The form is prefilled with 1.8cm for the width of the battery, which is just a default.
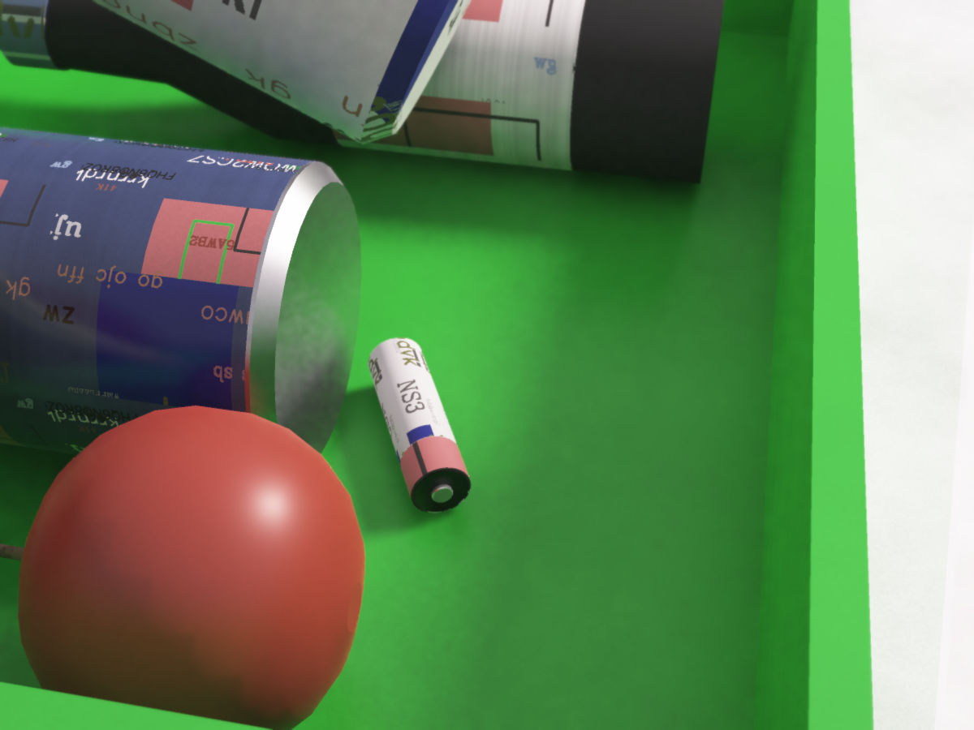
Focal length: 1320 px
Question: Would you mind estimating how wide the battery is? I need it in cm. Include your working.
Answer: Depth ≈ 31.4 cm
Edges: (390, 434), (445, 416)
Span in pixels = sqrt((445 - 390)^2 + (434 - 416)^2) = 58 px
Real span = depth * span in pixels / focal length = 31.4 * 58 / 1320 = 1.4 cm
